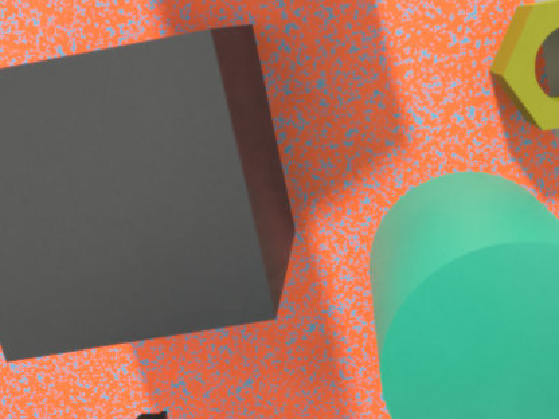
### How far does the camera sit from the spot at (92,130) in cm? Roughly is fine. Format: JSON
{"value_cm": 11}

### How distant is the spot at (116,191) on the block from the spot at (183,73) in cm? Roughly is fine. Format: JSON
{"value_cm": 2}

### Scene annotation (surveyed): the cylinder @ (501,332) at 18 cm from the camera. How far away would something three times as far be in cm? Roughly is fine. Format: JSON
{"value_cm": 54}

